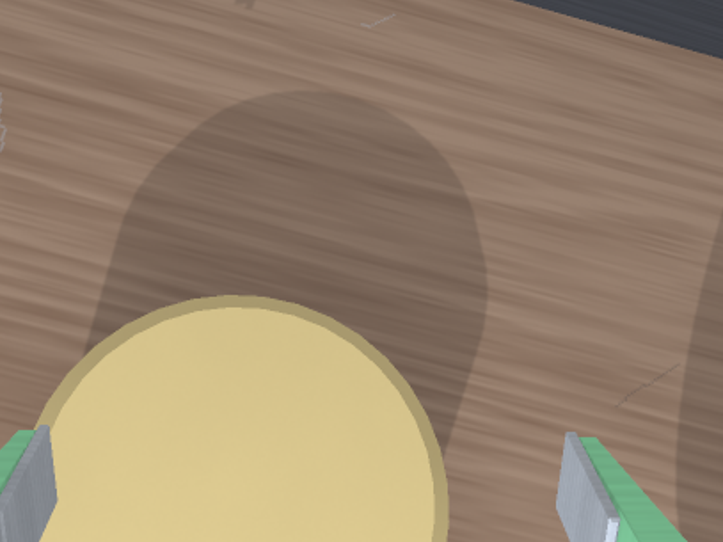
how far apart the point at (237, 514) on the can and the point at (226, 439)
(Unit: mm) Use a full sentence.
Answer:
From the point at (237, 514) on the can to the point at (226, 439) it is 15 millimetres.
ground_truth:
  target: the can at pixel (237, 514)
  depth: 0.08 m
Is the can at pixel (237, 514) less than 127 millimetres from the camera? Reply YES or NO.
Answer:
YES
